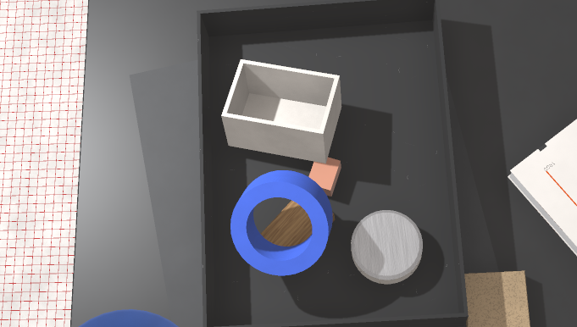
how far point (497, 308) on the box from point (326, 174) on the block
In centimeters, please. 26cm
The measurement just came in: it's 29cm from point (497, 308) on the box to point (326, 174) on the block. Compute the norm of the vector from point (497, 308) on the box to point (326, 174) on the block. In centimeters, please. 29cm
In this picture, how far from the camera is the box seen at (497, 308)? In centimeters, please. 143cm
